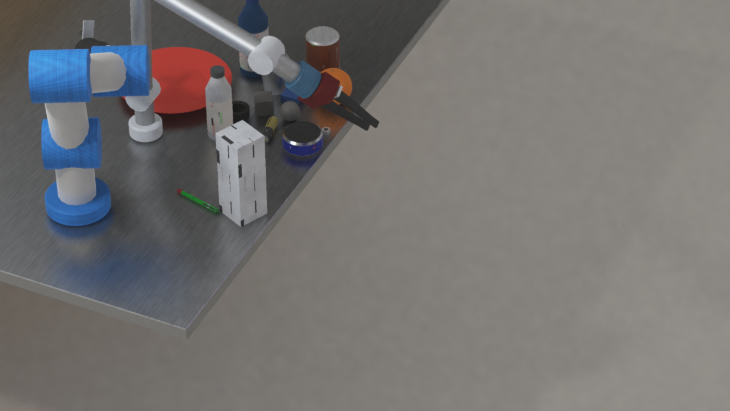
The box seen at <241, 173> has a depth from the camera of 4.11 metres.
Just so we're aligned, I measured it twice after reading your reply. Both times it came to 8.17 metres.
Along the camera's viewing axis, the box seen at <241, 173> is 8.17 metres out.
